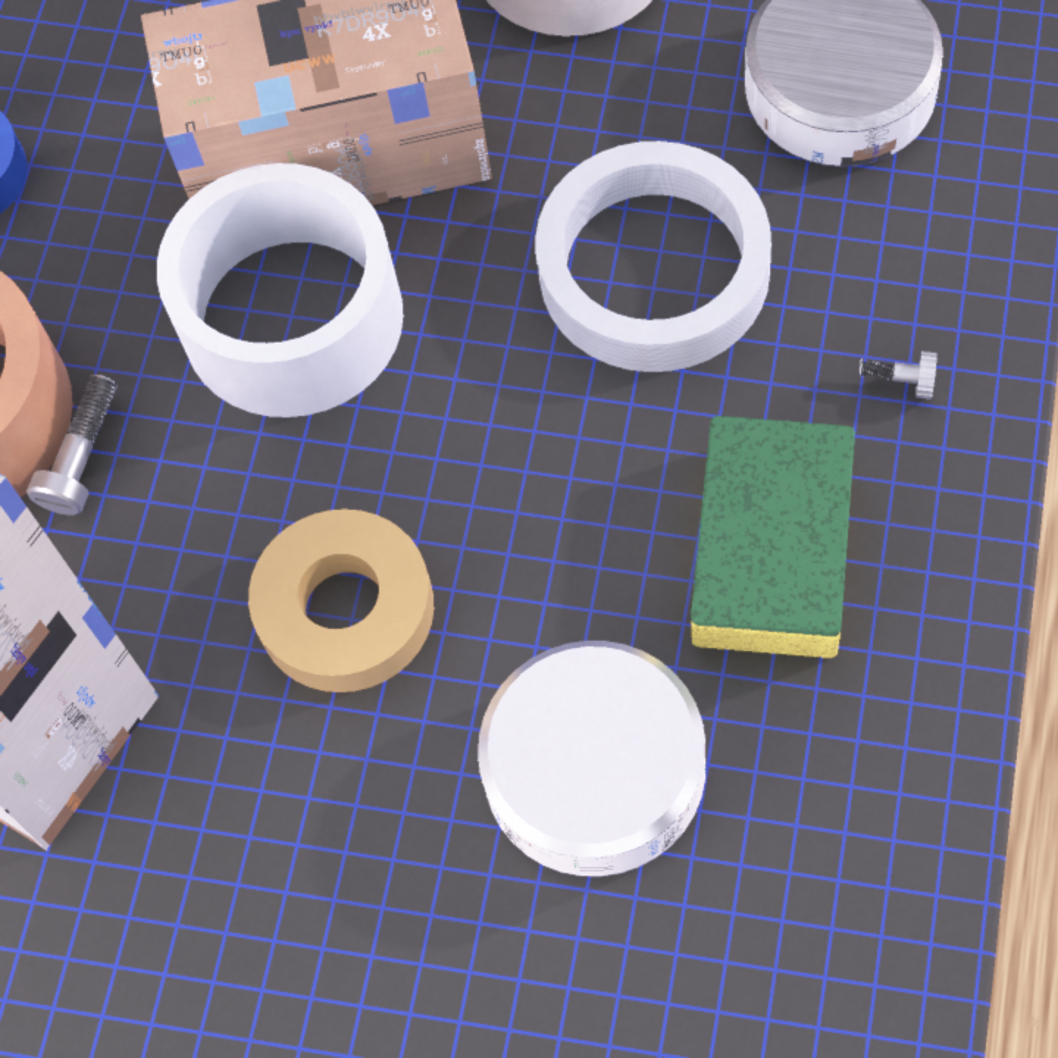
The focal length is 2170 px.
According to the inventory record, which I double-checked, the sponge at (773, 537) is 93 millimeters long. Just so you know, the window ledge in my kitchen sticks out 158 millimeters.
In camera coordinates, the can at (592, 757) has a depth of 802 millimeters.
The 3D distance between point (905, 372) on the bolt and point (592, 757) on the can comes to 213 millimeters.
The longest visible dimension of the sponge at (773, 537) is 93 millimeters.
